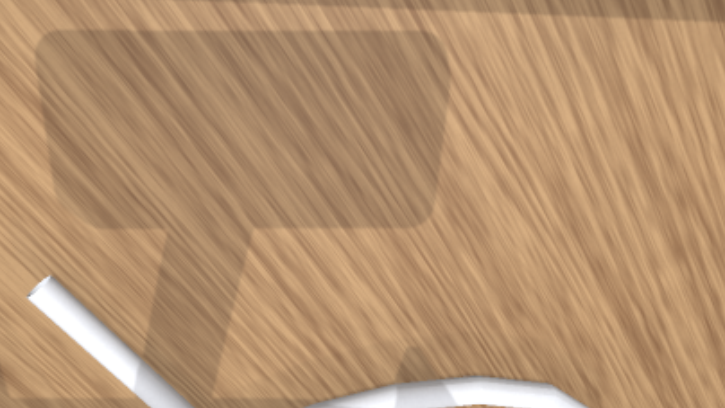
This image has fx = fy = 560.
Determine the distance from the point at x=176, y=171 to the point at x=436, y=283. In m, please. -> 0.063 metres.
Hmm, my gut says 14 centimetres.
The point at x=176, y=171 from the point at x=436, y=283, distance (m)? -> 0.063 metres.
